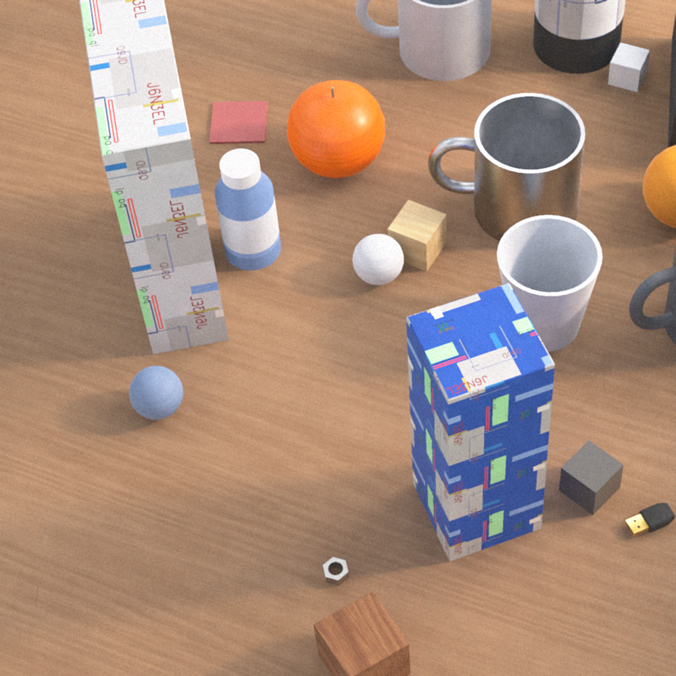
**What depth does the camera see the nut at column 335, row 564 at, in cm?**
It's roughly 111.8 centimeters from the lens.

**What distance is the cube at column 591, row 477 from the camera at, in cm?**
It's roughly 111.7 centimeters from the lens.

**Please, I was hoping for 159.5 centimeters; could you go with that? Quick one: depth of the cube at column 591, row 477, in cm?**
Estimated at 111.7 centimeters.

